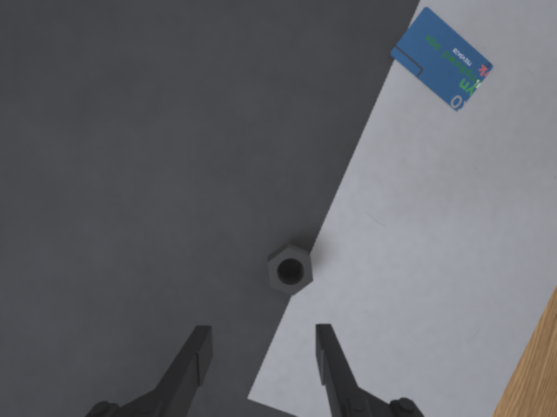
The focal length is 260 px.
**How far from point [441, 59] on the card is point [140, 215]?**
31 cm

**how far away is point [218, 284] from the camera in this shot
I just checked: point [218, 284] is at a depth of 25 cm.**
25 cm

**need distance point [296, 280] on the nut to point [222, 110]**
17 cm

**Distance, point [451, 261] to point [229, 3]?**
32 cm

